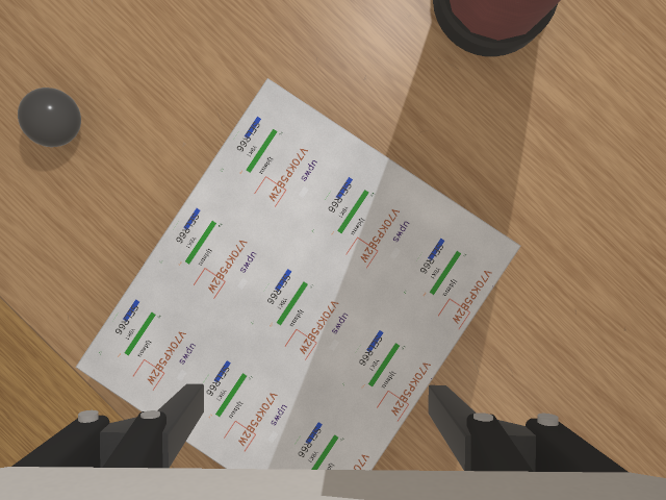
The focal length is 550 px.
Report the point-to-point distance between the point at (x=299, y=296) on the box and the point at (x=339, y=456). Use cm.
11
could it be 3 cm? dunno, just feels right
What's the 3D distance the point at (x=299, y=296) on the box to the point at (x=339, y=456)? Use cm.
11
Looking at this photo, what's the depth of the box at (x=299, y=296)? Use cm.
37
